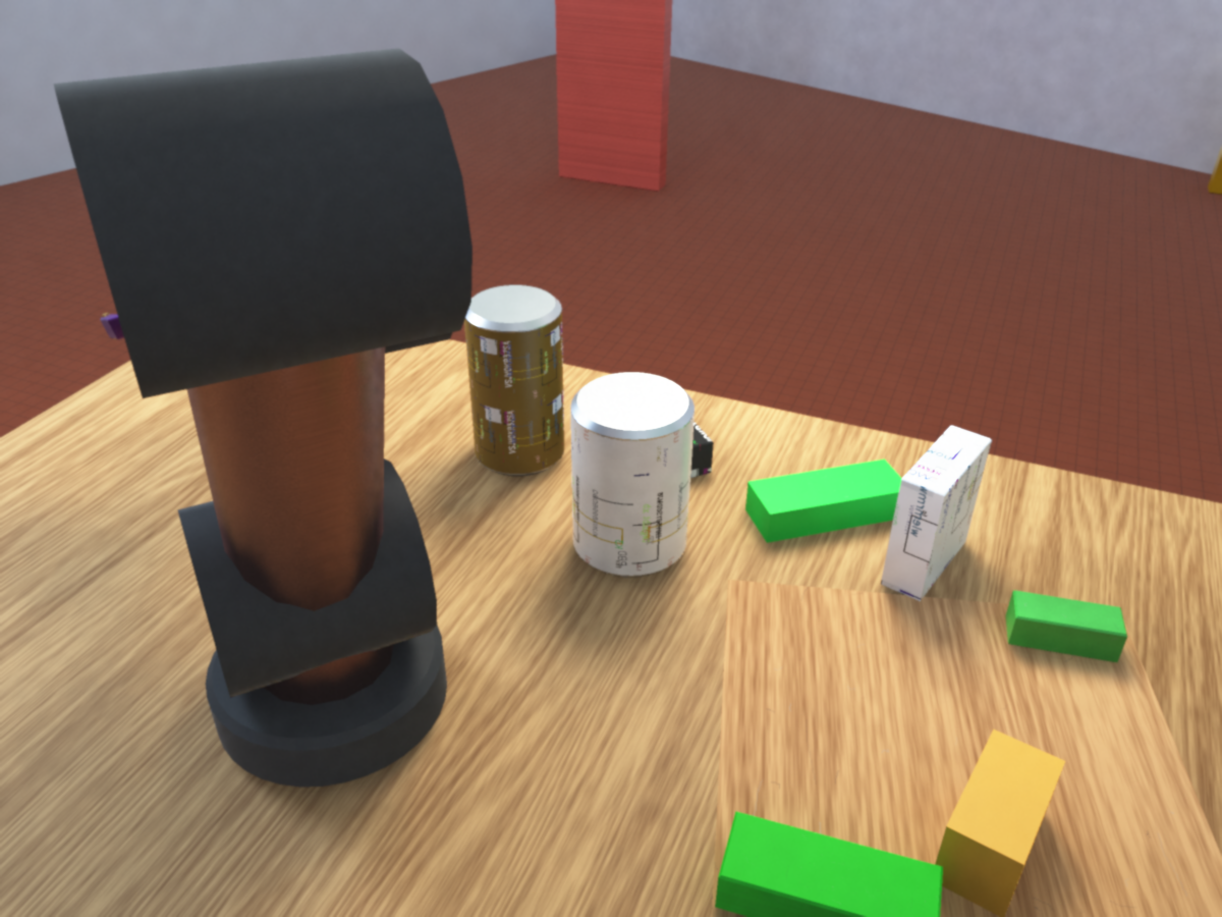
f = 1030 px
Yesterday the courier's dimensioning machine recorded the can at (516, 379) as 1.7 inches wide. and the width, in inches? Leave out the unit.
1.7

